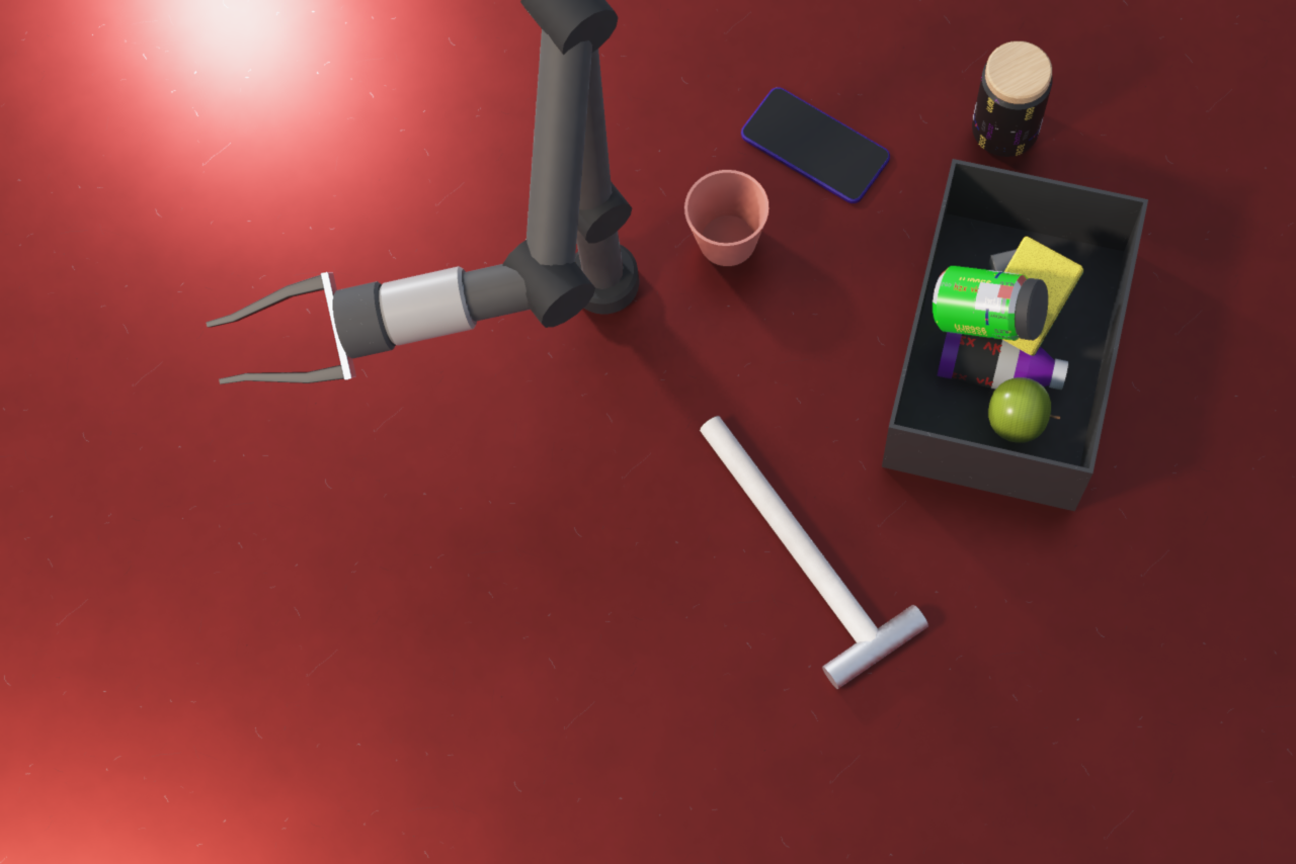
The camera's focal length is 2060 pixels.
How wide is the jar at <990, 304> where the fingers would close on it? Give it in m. 0.06
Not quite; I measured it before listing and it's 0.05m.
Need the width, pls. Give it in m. 0.05
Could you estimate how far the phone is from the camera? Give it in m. 1.77
